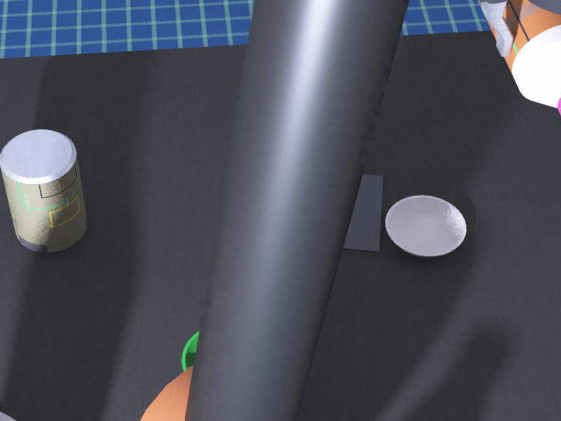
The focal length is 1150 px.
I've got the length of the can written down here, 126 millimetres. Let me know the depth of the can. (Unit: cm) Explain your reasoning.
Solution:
Physical size ≈ 12.6 cm (your figure)
Endpoints: (33, 130), (53, 252)
Size in pixels = √((53 - 33)² + (252 - 130)²) = 124 px
Depth = focal length · physical size / size in pixels = 1150 · 12.6 / 124 = 116.9 cm
